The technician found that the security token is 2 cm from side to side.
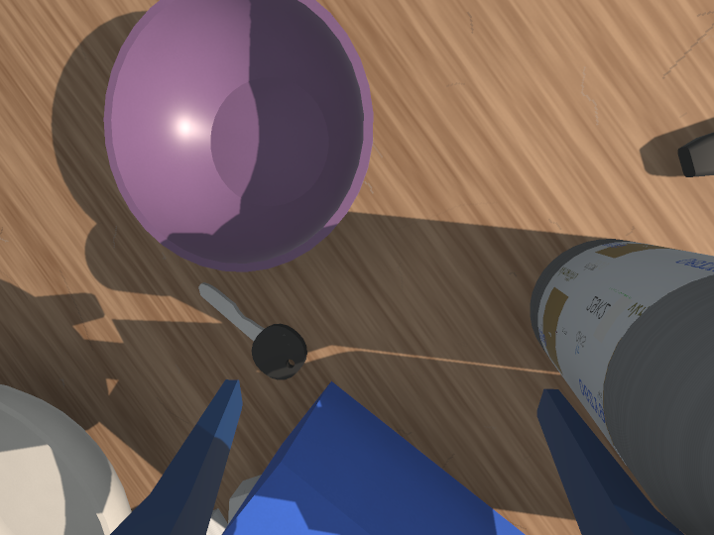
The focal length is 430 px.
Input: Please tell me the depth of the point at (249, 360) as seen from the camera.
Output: Approximately 19.5 cm
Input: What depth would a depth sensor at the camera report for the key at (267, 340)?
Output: Approximately 18.8 cm
